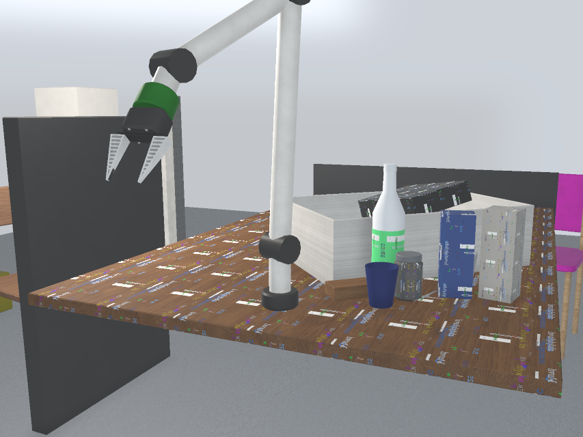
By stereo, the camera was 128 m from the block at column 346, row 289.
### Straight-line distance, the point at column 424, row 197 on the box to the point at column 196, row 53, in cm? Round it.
71 centimetres.

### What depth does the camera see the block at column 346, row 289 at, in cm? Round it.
Roughly 128 centimetres. The 128 m figure must have the wrong number or unit.

